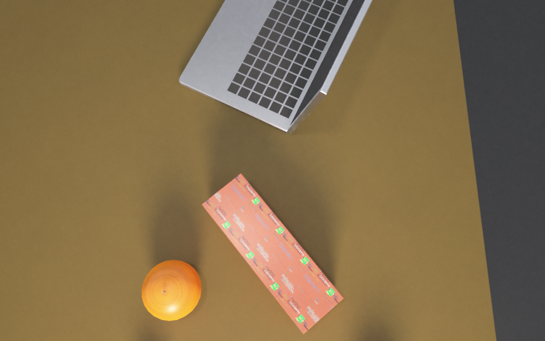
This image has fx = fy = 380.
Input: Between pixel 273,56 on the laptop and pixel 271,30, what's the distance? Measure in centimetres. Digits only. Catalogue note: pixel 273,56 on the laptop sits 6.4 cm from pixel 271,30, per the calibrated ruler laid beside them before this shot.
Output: 6.4
